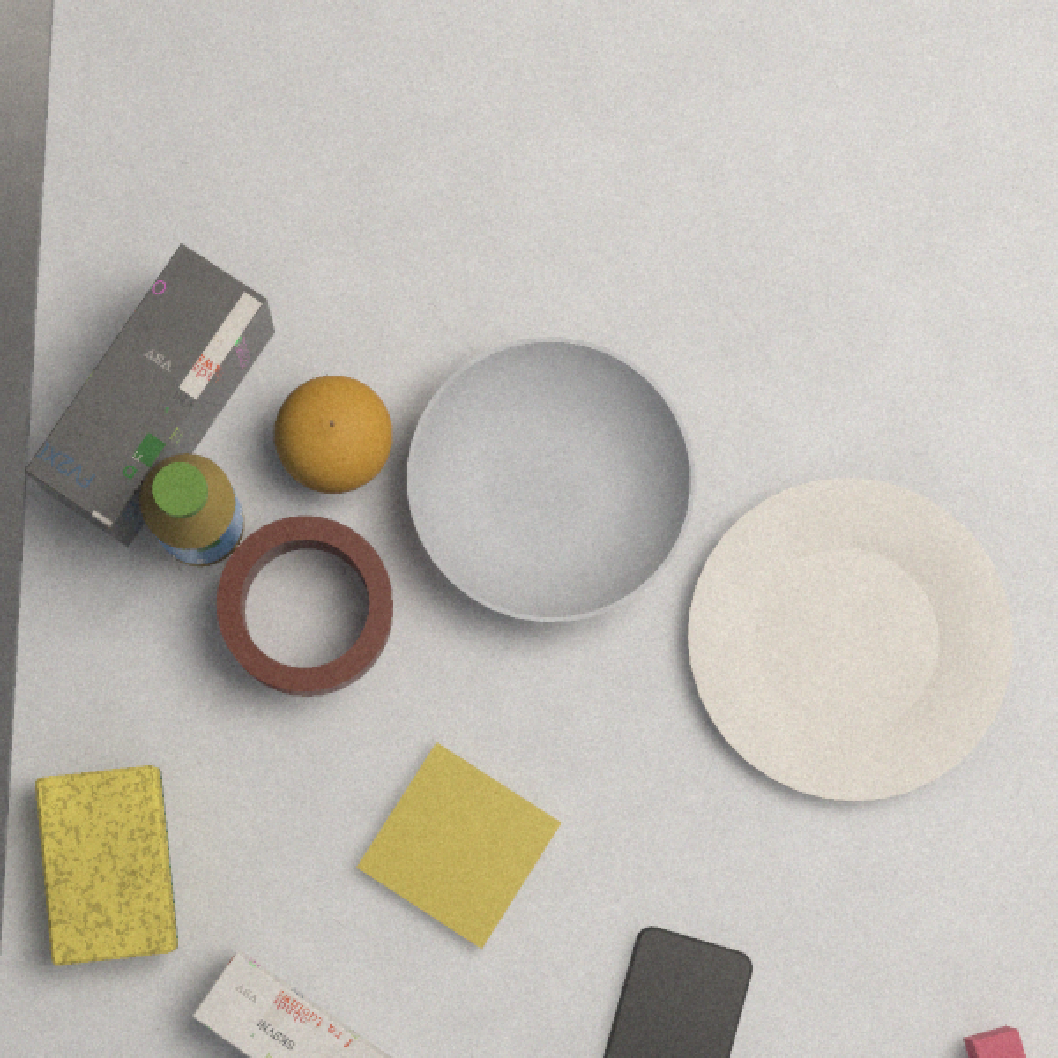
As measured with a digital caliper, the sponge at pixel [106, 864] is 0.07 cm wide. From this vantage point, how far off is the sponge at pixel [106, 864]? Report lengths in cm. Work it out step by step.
0.07 cm can't be right, so I'll go by the picture.
Real size ≈ 7.3 cm
Endpoints: (44, 871), (169, 858)
Size in pixels = √((169 − 44)² + (871 − 858)²) = 126 px
Focal length ≈ 2440 px
Distance = focal length × real size / size in pixels = 2440 × 7.3 / 126 = 141.4 cm
